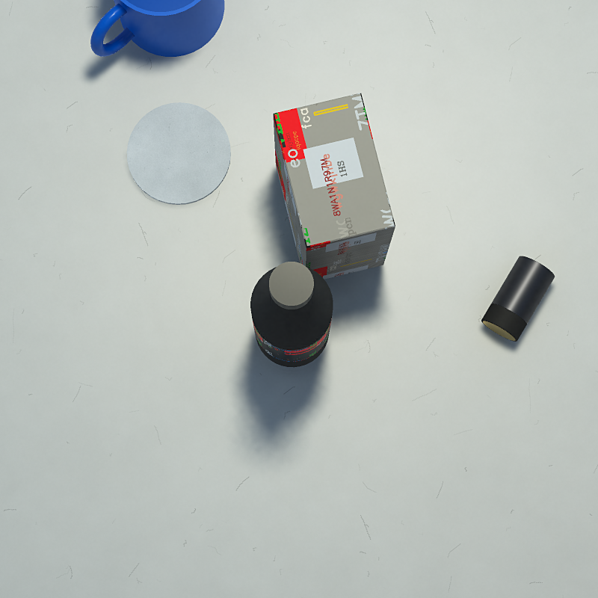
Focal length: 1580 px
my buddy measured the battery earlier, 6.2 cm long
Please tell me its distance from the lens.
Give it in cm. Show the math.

Actual span ≈ 6.2 cm, as given
Edge pixels: (497, 333), (538, 263)
Span in pixels = √((538 − 497)² + (333 − 263)²) = 81 px
Distance = focal length × actual span / span in pixels = 1580 × 6.2 / 81 = 120.9 cm
